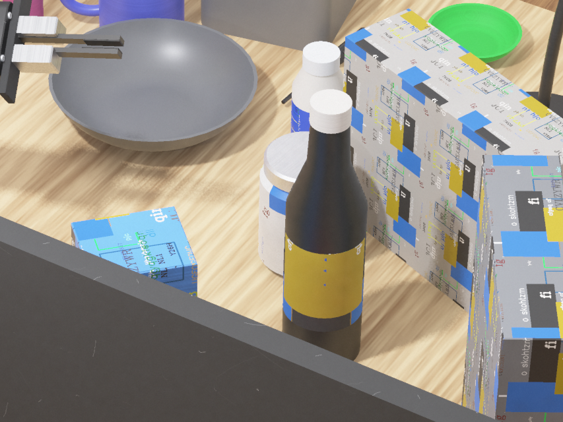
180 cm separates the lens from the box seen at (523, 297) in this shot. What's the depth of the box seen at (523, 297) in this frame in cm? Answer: 180 cm
